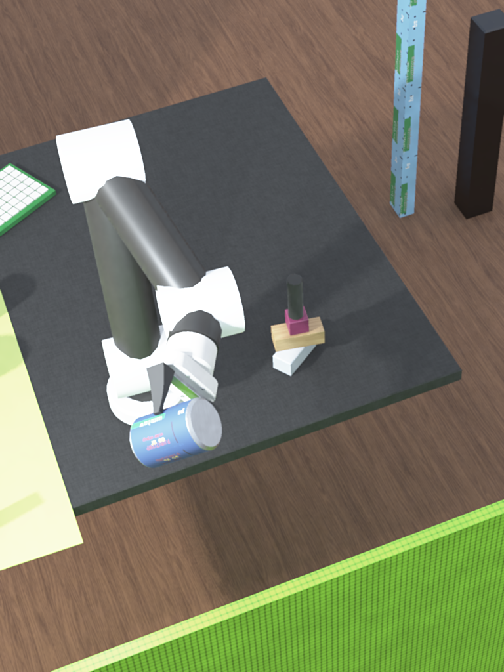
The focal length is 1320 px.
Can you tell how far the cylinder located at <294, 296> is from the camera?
about 215 centimetres
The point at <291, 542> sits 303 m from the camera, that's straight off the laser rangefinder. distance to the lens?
About 303 centimetres, going by the photo. Is 303 m a typo?
